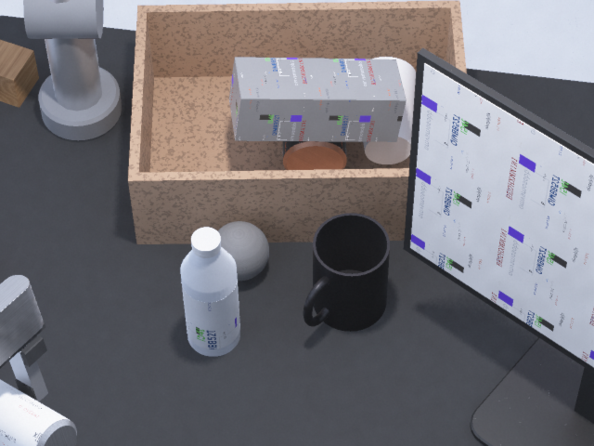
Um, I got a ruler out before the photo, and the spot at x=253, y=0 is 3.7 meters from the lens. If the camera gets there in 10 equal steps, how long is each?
0.37 meters

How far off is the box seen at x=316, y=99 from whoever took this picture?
2.18 meters

